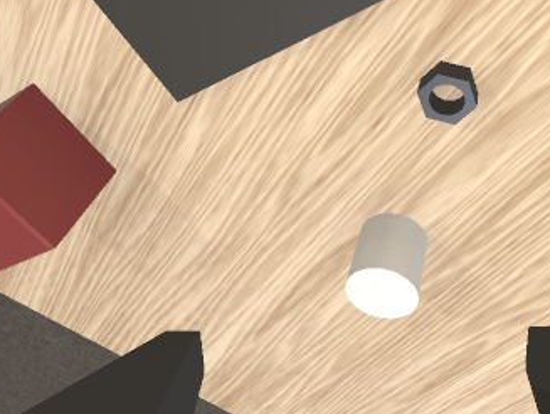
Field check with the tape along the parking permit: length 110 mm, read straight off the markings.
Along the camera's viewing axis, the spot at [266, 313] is 297 mm out.
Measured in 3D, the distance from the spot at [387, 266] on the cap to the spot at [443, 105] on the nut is 58 mm.
